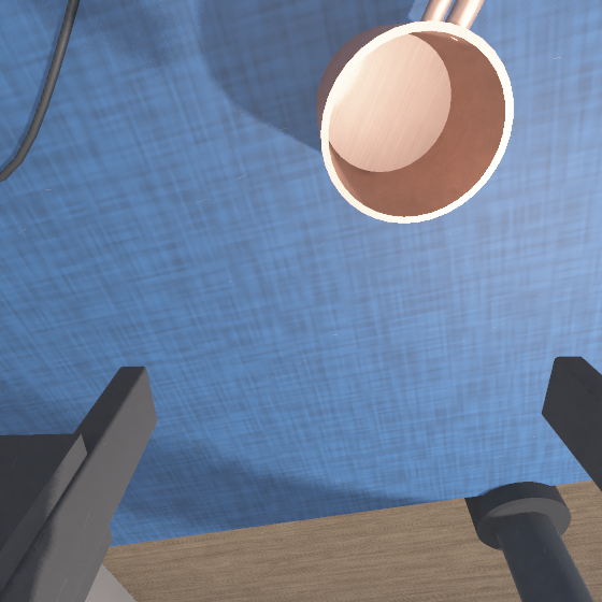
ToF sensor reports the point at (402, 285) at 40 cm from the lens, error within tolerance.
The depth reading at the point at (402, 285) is 40 cm.
